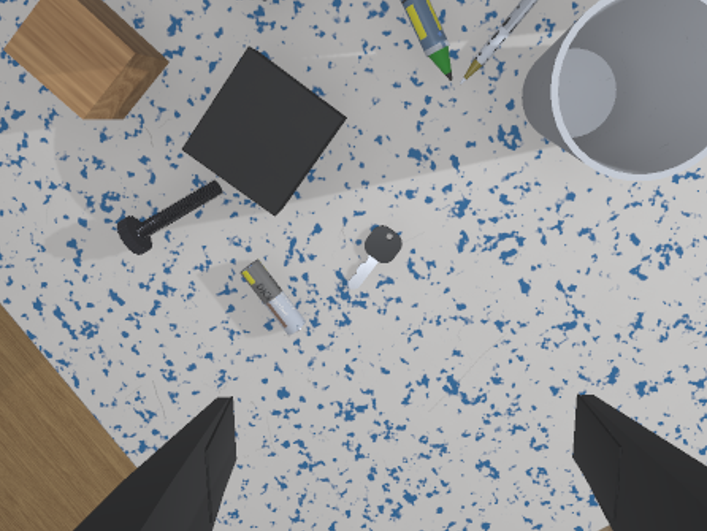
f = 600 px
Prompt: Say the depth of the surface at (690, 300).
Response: It's about 14.7 inches away.

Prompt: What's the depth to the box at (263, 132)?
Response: About 13.1 inches.

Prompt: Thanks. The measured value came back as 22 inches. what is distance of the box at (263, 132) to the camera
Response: The answer is 22 inches.

